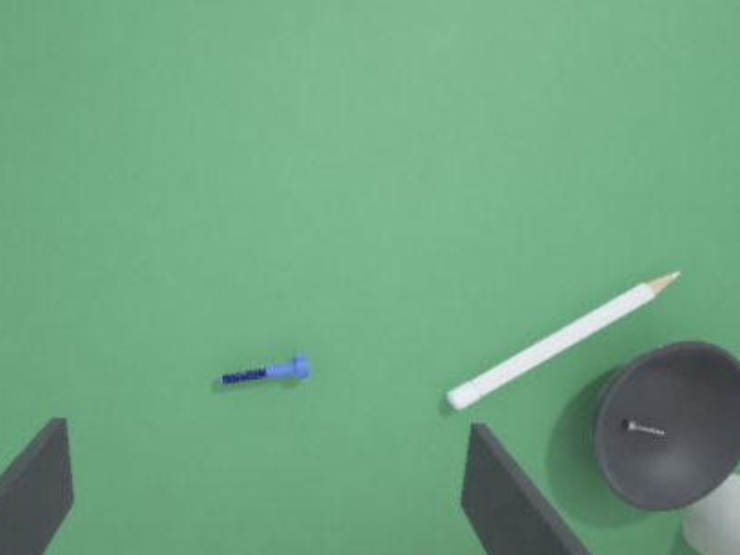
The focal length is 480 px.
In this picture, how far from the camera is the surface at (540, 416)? 27.9 cm
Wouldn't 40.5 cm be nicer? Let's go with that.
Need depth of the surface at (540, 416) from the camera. 27.9 cm
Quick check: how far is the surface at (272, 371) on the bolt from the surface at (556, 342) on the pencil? 14.6 cm
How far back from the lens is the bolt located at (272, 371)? 22.2 cm
